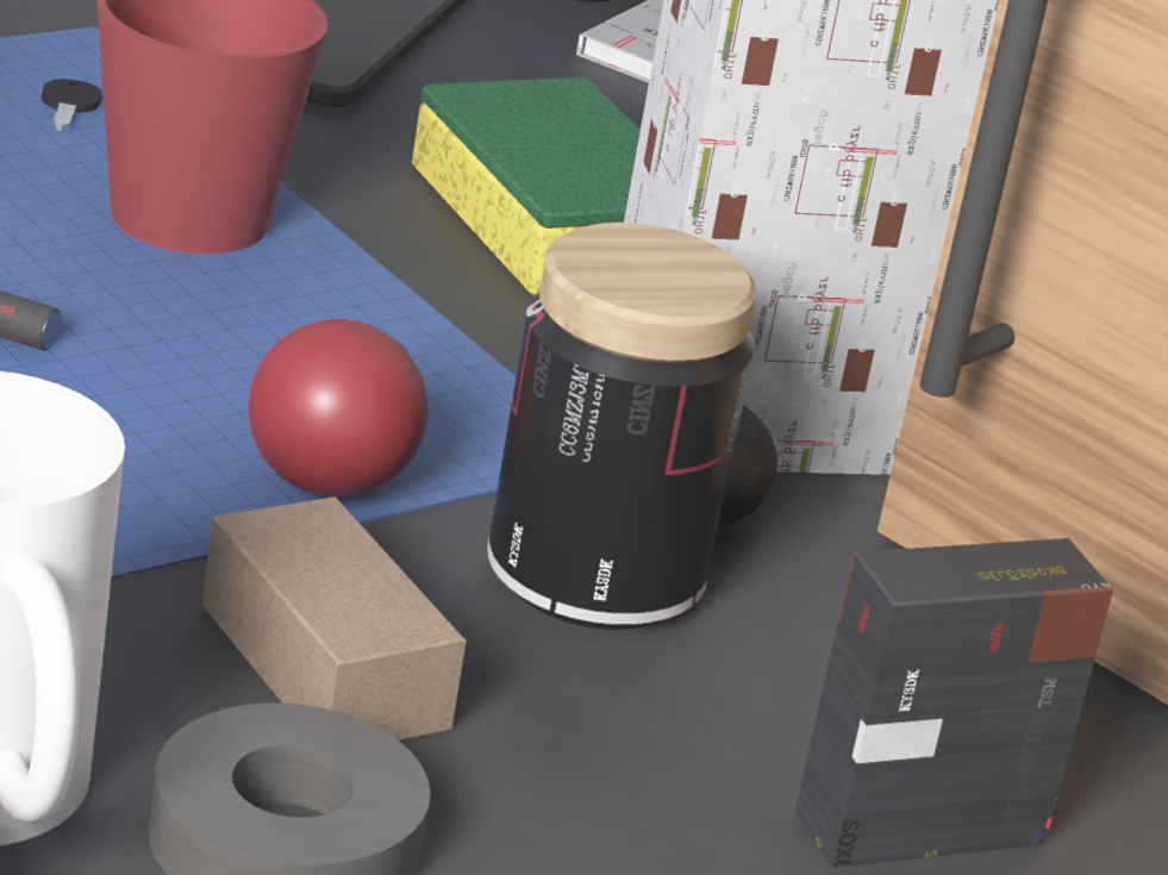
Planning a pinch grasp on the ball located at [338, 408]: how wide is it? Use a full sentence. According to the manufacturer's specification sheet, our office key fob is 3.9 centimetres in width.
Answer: In reality, the ball located at [338, 408] is 5.4 centimetres wide.
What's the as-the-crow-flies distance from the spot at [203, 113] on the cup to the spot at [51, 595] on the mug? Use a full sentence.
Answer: The Euclidean distance from the spot at [203, 113] on the cup to the spot at [51, 595] on the mug measures 35.3 centimetres.
